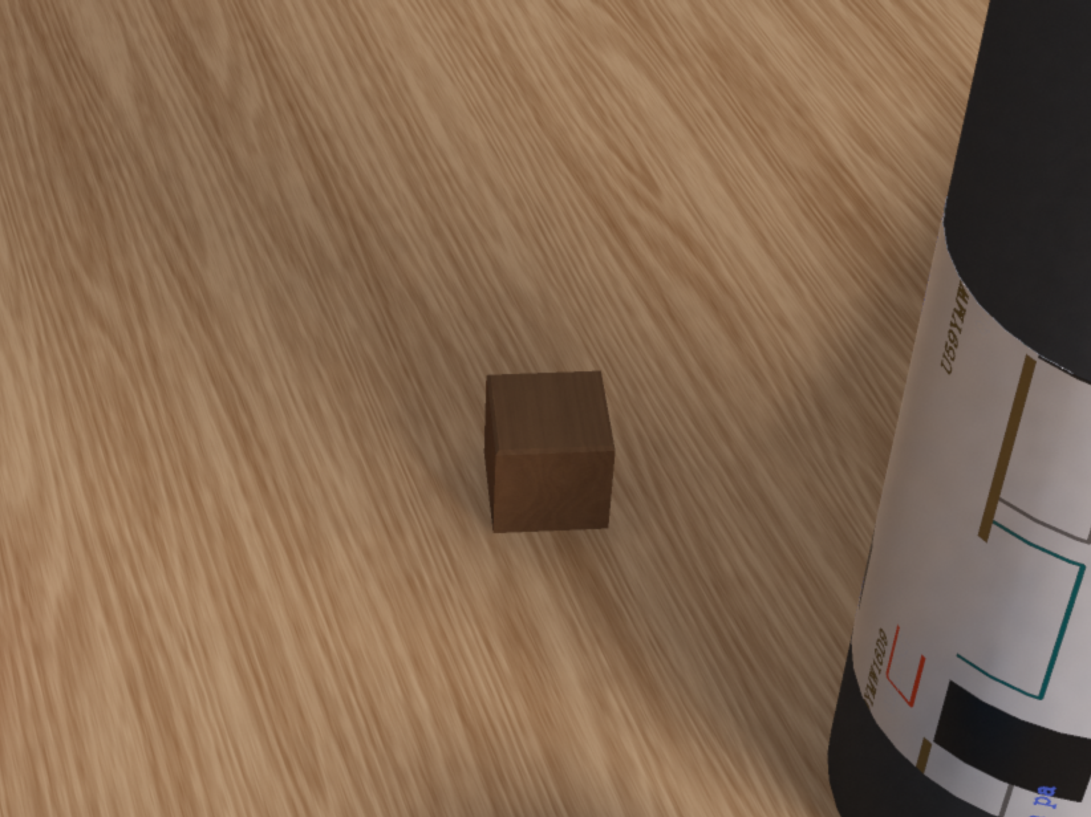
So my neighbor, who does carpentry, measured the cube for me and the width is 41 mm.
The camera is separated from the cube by 644 mm.
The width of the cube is 41 mm.
